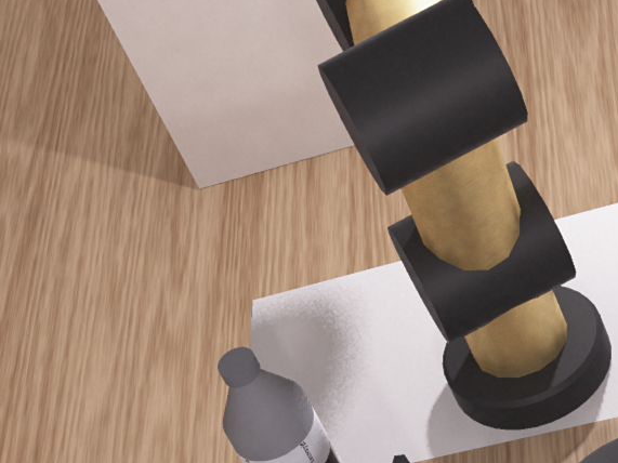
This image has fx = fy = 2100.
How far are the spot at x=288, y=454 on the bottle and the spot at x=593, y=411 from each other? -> Approx. 0.26 m
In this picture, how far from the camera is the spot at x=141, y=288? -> Approx. 3.02 m
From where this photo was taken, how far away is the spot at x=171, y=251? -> Approx. 3.05 m
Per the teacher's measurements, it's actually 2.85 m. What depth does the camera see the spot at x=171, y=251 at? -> 2.85 m
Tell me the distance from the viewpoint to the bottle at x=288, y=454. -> Approx. 1.5 m
